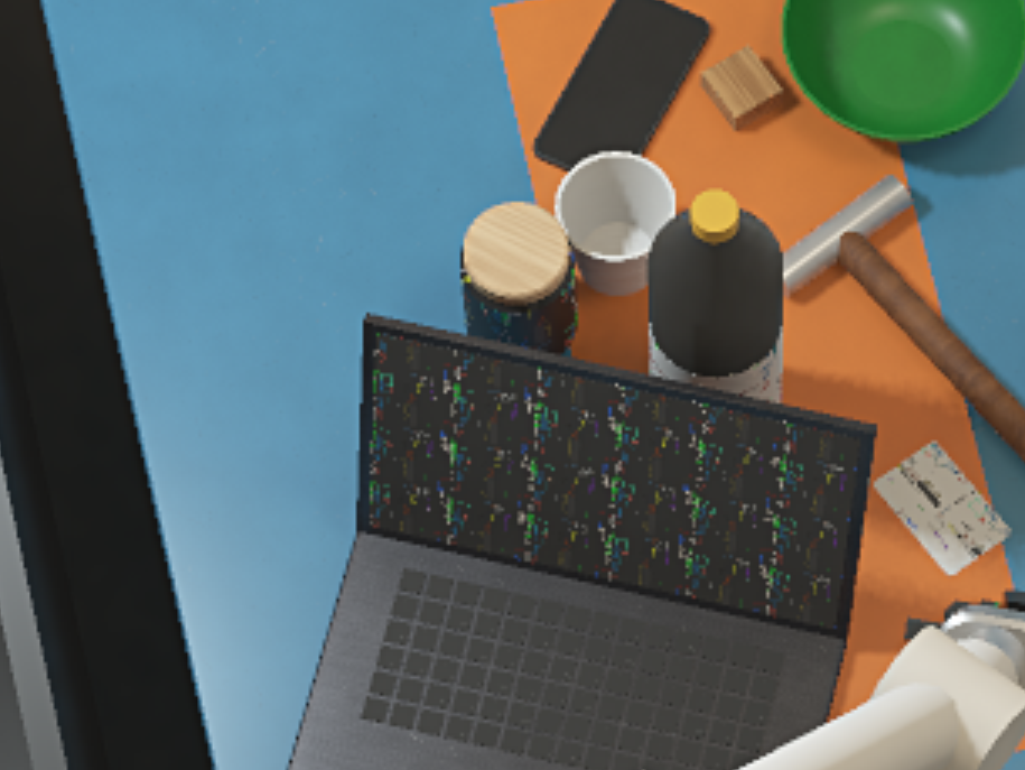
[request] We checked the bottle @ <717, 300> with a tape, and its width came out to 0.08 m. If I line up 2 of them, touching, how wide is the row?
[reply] That would be 0.16 m.
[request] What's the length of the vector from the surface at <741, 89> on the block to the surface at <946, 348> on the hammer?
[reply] Straight line: 0.23 m.
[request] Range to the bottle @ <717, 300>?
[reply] The depth is 3.45 m.
